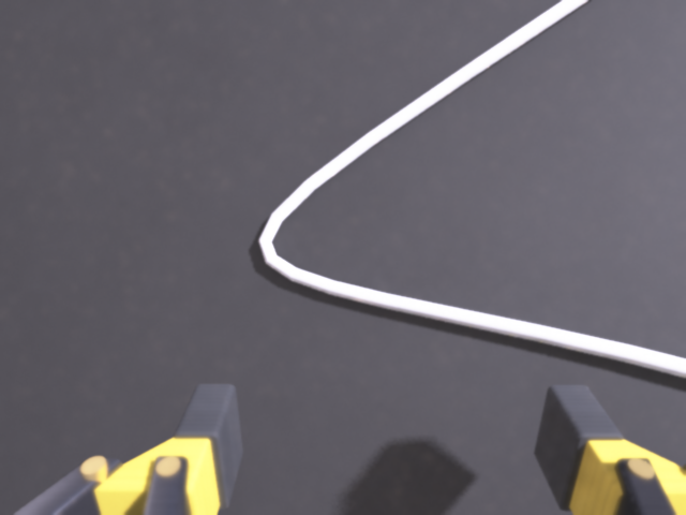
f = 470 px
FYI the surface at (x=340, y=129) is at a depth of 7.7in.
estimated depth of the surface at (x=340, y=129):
7.7in
